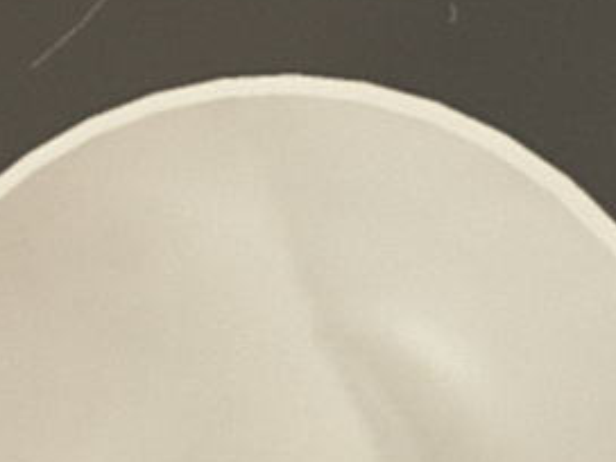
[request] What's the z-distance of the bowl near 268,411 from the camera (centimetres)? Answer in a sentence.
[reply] Seen from the camera, the bowl near 268,411 lies at a depth of 20.9 centimeters.
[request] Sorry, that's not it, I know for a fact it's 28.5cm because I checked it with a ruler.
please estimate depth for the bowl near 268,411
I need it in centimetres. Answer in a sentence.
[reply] Seen from the camera, the bowl near 268,411 lies at a depth of 28.5 centimeters.
